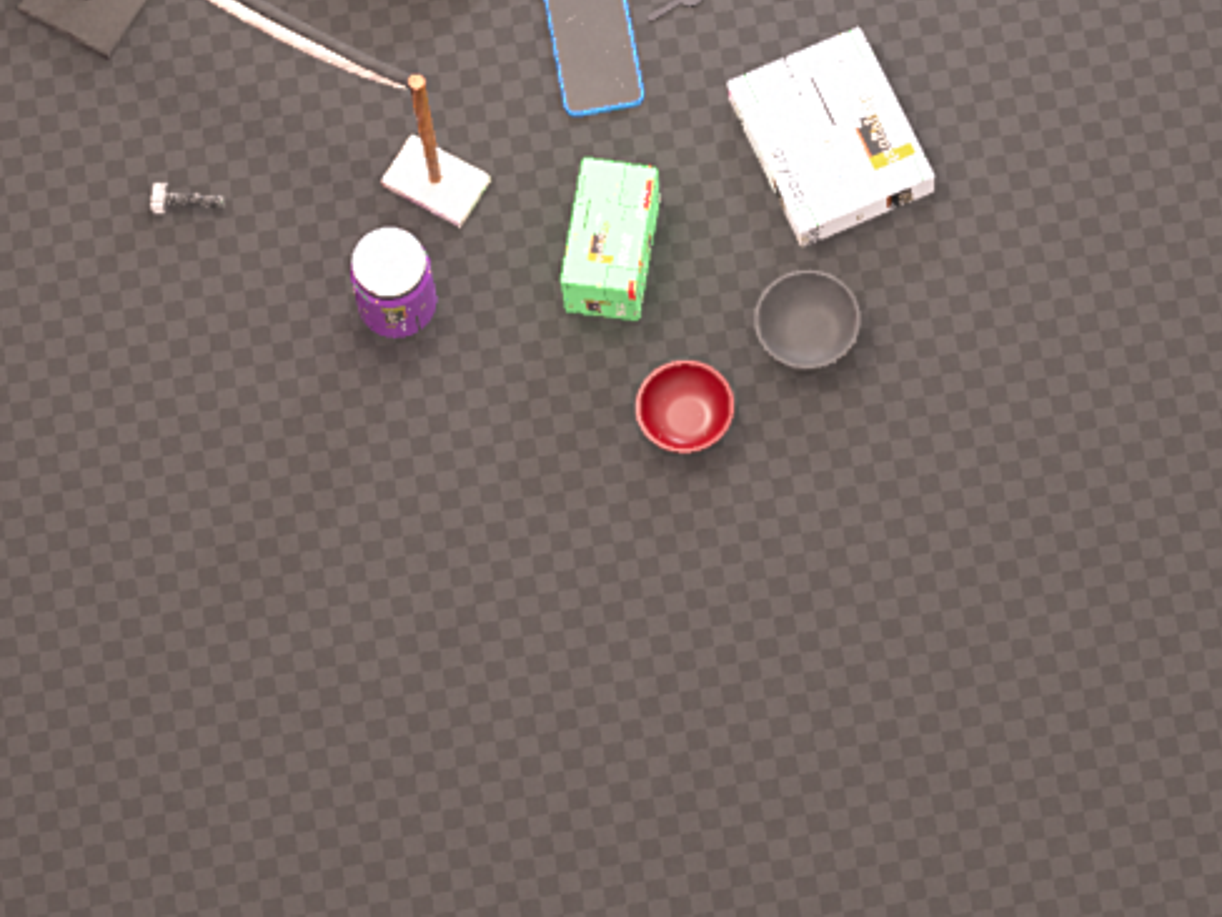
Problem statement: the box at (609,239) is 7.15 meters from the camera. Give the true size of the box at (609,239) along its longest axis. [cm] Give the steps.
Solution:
Depth ≈ 715.0 cm (from the question)
Opposite edges: (597, 313), (624, 163)
Size in the image = √((624 − 597)² + (313 − 163)²) = 152 px
Focal length ≈ 6110 px
Physical size = depth × size in the image ÷ focal length = 715.0 × 152 ÷ 6110 = 17.8 cm
